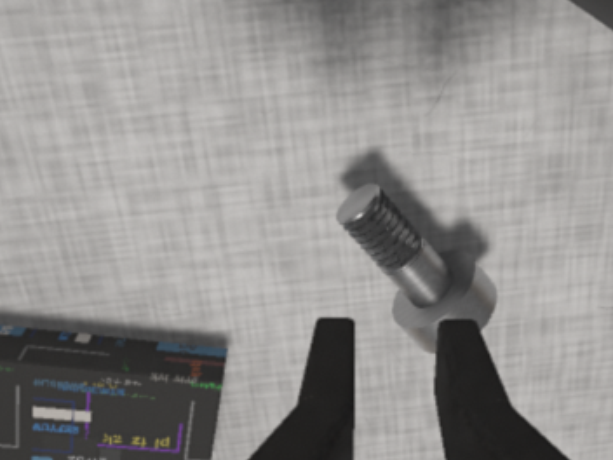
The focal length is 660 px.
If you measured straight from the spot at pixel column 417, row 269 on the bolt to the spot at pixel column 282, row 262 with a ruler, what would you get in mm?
57
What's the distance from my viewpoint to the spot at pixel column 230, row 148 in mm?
241
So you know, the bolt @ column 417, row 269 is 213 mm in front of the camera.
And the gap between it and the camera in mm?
213
